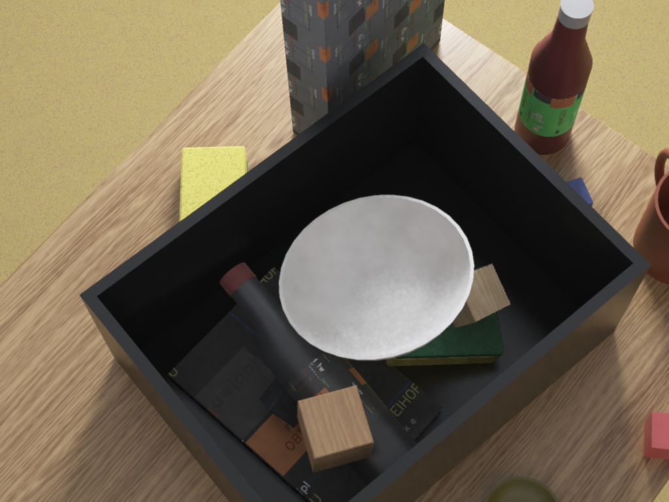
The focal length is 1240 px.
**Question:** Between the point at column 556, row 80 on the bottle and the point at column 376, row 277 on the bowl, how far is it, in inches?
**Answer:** Roughly 10.1 in.

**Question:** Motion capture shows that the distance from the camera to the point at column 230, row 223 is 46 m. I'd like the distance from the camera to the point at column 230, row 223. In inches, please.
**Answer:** Roughly 45.6 in. The 46 m figure must have the wrong number or unit.

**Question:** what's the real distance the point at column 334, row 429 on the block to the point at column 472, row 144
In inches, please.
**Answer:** Roughly 13.2 in.

